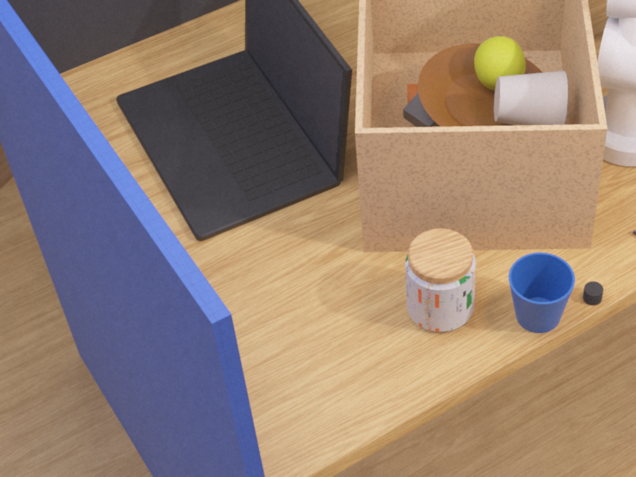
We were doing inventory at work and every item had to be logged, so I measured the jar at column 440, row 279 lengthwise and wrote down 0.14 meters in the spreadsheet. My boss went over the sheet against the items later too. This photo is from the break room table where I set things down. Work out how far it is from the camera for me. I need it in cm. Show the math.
True size ≈ 14.0 cm (from the question)
Endpoints: (440, 228), (440, 330)
Size in pixels = 330 - 228 = 102 px
Focal length ≈ 1280 px
Distance from the camera = focal length * true size / size in pixels = 1280 * 14.0 / 102 = 175.7 cm
